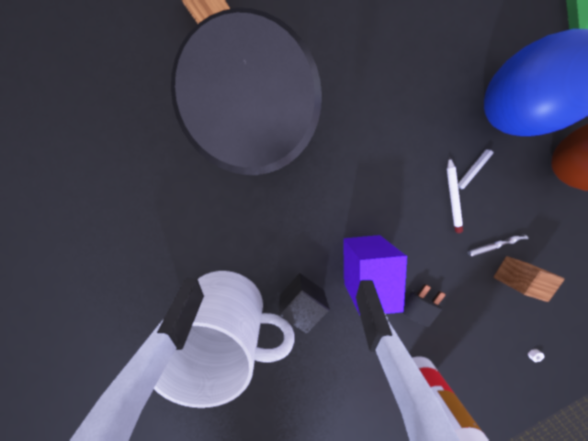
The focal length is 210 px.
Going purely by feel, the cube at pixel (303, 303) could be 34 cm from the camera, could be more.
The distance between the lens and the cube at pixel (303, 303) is 22 cm.
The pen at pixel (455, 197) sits 23 cm from the camera.
